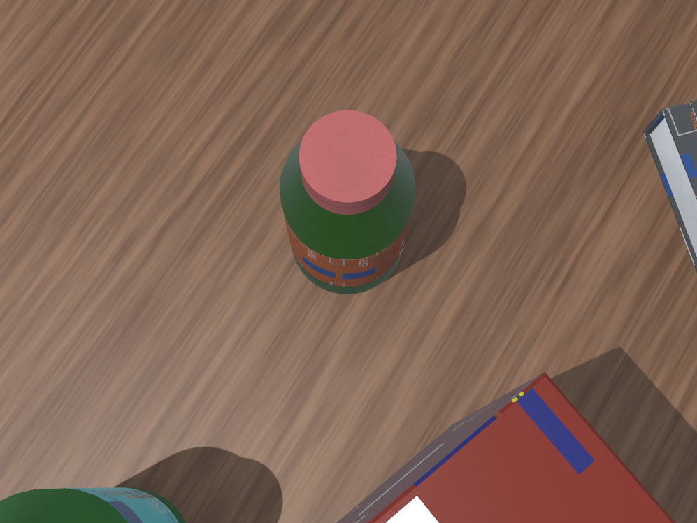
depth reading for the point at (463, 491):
7.3 in
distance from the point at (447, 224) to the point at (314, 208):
3.9 in
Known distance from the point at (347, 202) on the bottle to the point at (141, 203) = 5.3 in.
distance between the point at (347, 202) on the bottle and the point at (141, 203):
5.3 in
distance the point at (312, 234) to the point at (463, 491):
5.3 in
